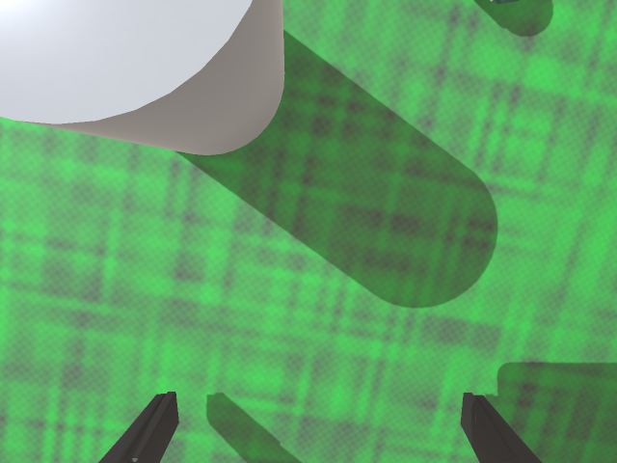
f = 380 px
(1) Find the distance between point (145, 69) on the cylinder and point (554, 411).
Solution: My estimate is 5.8 in.
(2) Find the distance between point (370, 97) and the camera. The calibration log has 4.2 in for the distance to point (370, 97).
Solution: That's 4.2 in.
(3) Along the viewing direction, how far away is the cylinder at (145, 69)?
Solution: The camera is 1.4 in from the cylinder at (145, 69).
